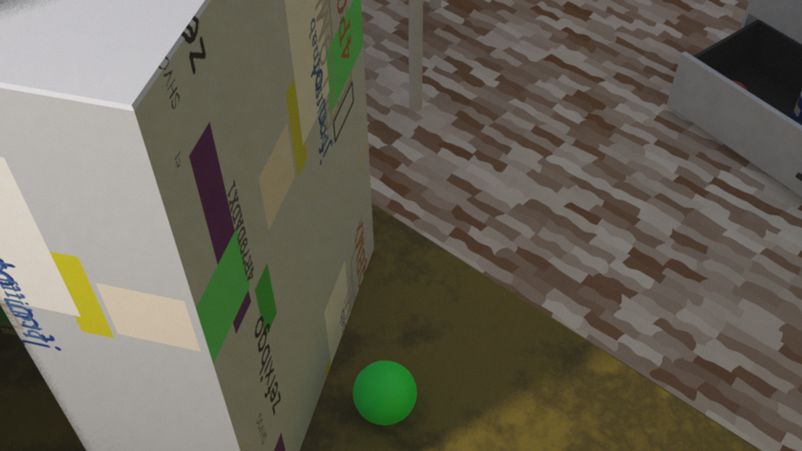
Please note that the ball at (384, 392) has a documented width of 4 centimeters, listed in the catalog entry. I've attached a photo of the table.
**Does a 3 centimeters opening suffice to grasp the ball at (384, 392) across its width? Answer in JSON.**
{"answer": false}

